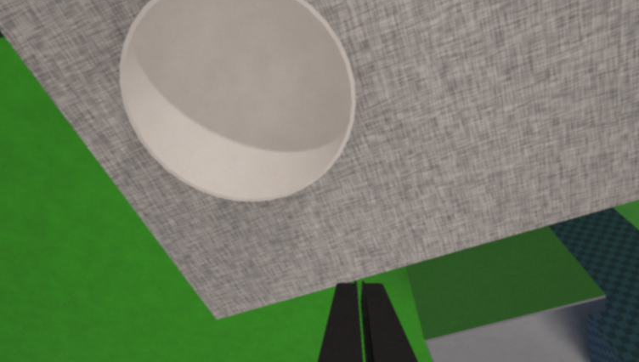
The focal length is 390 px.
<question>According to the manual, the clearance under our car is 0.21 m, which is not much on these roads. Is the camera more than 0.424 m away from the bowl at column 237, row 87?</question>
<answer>no</answer>
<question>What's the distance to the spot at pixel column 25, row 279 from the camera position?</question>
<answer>1.561 m or so.</answer>
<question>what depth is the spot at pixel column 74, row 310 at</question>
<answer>Roughly 1.642 m from the viewpoint.</answer>
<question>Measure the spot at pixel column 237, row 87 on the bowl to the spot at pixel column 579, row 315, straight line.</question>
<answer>Roughly 1.118 m.</answer>
